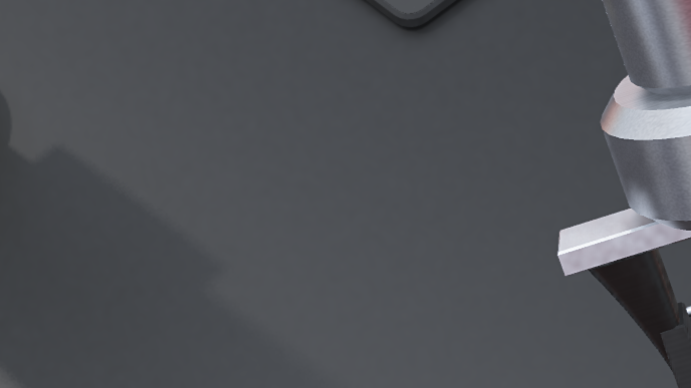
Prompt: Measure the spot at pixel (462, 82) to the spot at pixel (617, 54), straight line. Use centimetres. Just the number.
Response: 6.8

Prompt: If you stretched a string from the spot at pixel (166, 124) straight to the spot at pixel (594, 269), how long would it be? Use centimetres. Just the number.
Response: 50.2

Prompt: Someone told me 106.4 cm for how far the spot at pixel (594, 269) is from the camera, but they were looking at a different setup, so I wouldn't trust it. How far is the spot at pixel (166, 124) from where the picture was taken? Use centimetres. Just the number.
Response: 95.4

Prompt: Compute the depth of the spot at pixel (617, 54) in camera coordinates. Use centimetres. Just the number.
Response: 94.4

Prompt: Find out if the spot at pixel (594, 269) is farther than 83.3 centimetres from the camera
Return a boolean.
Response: False

